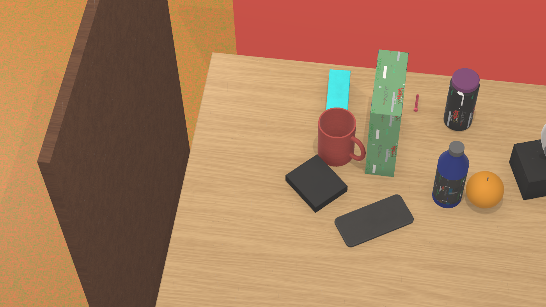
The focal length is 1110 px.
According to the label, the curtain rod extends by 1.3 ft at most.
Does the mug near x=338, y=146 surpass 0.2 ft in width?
yes
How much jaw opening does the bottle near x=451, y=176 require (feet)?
0.2
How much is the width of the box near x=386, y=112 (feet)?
0.2
